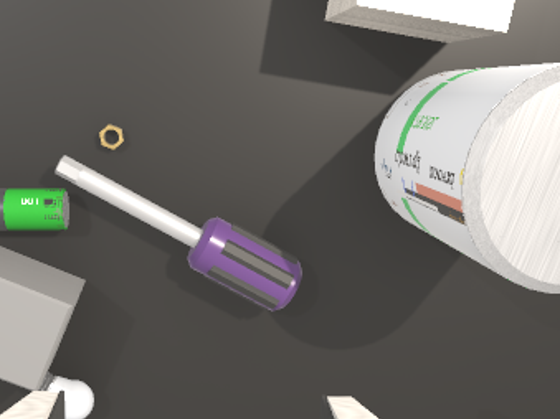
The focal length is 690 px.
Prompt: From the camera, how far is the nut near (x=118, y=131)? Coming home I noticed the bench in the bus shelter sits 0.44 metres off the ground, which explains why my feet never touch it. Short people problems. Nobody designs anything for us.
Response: About 0.3 metres.

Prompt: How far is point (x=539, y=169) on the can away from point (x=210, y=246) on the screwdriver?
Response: roughly 0.14 metres

